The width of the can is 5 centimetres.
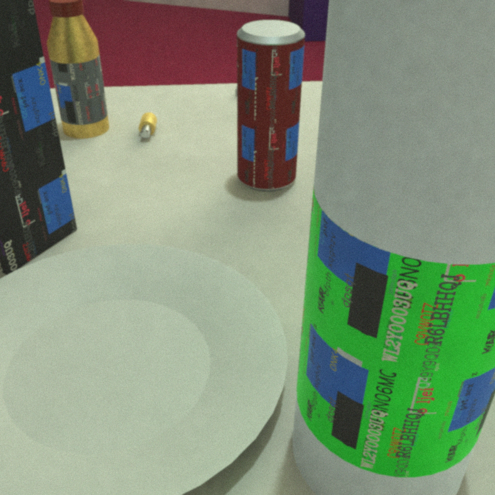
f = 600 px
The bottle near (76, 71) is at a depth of 56 centimetres.
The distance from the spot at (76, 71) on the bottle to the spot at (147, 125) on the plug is 8 centimetres.
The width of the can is 5 centimetres.
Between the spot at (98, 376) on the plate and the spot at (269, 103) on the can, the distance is 25 centimetres.
